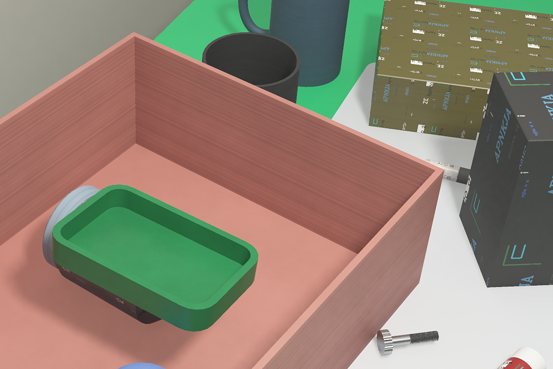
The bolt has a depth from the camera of 829 mm.
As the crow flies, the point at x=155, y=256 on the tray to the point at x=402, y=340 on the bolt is 201 mm.
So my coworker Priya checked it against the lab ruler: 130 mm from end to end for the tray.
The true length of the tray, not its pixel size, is 130 mm.
